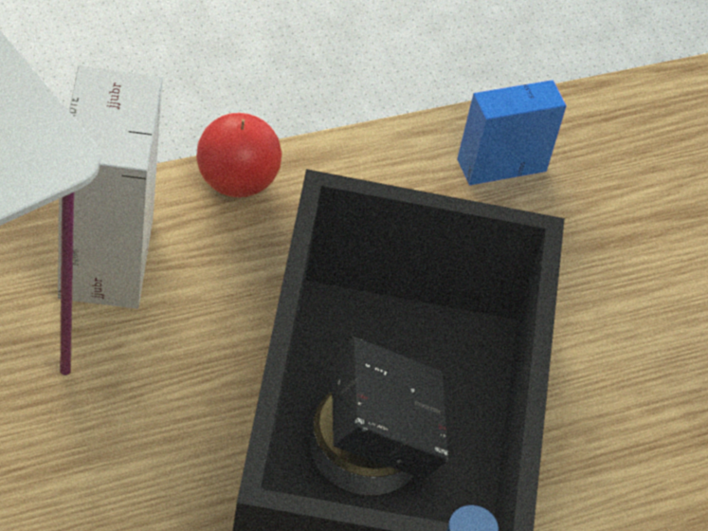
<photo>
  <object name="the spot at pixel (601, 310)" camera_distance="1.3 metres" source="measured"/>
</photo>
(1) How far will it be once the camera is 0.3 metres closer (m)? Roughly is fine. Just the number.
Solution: 1
